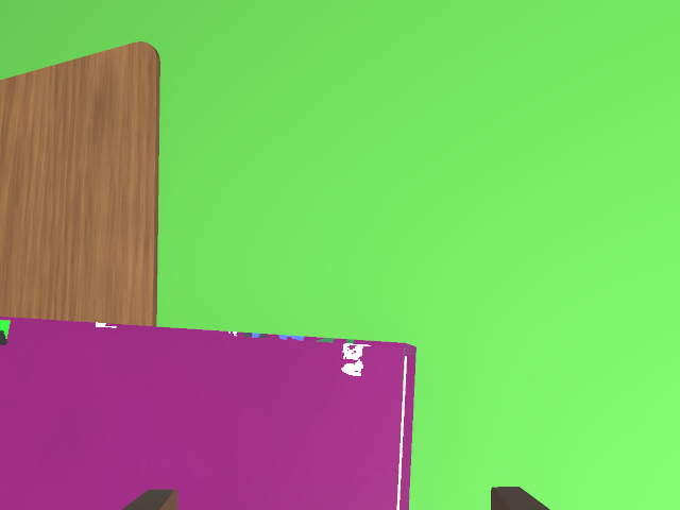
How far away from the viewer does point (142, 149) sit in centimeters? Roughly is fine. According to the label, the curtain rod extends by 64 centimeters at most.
16 centimeters
